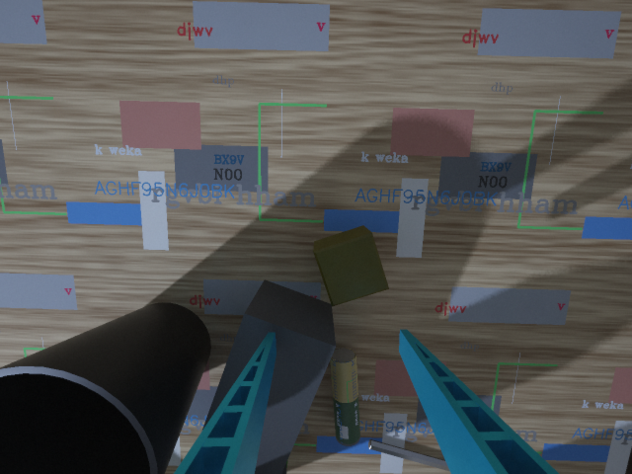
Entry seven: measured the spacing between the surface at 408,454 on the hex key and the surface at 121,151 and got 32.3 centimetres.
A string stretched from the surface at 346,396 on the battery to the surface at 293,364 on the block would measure 7.5 centimetres.
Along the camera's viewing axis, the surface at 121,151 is 20.7 centimetres out.
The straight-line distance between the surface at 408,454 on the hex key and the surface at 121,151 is 32.3 centimetres.
